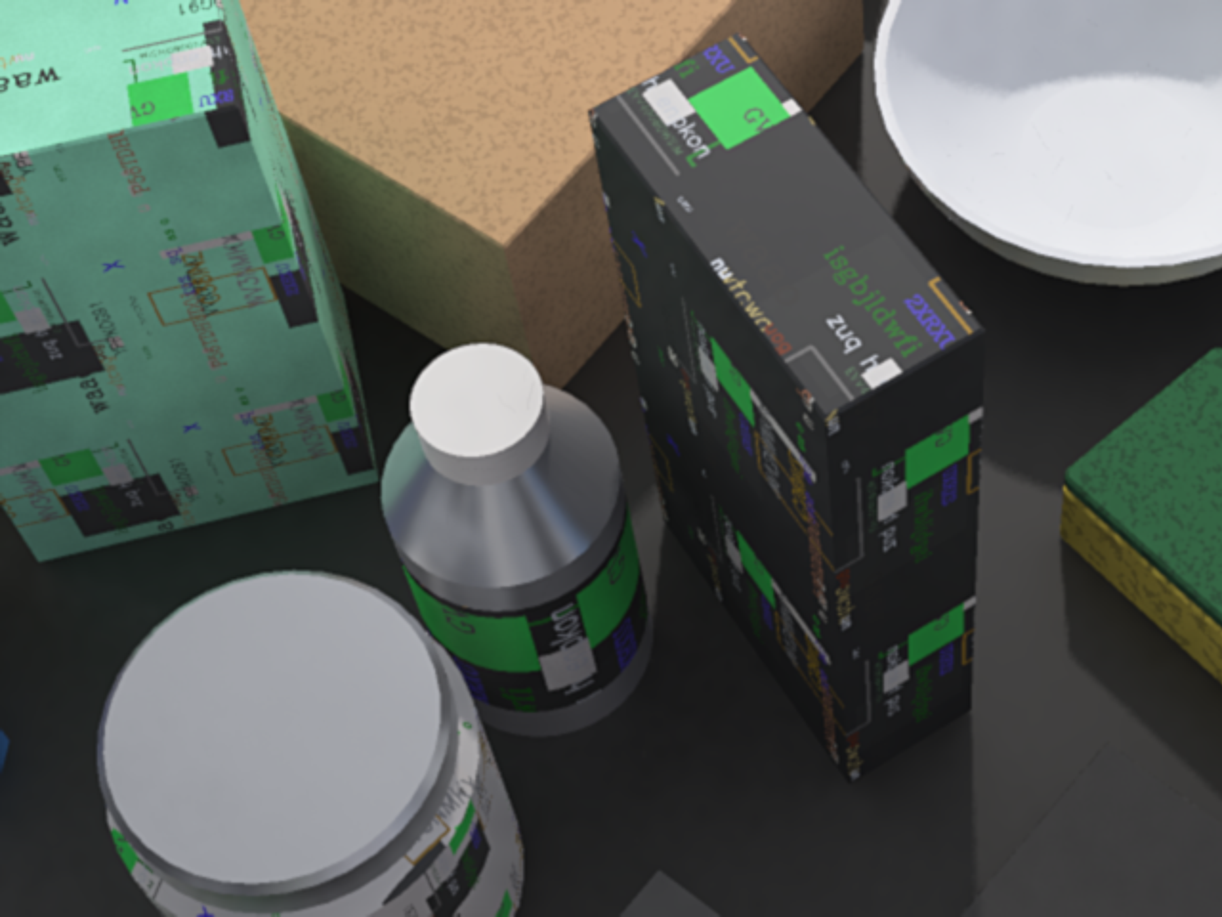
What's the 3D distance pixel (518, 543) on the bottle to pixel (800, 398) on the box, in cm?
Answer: Looks like 10.9 cm.
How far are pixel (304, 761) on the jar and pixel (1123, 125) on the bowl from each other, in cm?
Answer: Close to 32.9 cm.
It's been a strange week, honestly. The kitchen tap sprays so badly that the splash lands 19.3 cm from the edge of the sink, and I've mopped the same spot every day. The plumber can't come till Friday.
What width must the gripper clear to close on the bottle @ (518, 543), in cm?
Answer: Somewhere near 5.4 cm.
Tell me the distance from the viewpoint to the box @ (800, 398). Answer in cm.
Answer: The box @ (800, 398) sits about 49.2 cm away.
